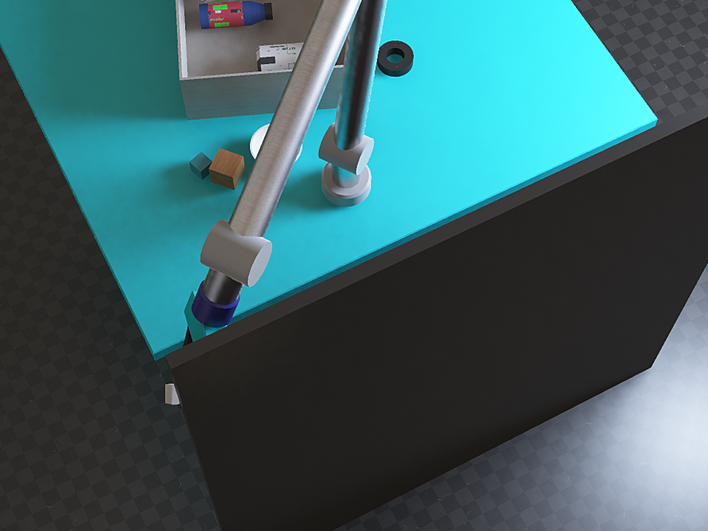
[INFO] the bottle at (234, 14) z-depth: 232 cm
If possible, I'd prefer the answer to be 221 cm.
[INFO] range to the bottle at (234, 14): 232 cm
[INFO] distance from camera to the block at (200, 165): 220 cm
